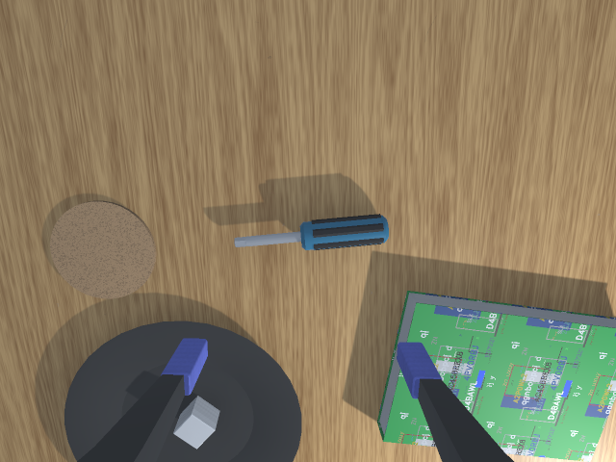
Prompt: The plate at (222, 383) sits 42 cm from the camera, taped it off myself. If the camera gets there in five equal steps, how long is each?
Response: 8.4 cm

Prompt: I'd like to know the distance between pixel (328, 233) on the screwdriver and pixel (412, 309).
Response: 11.7 cm

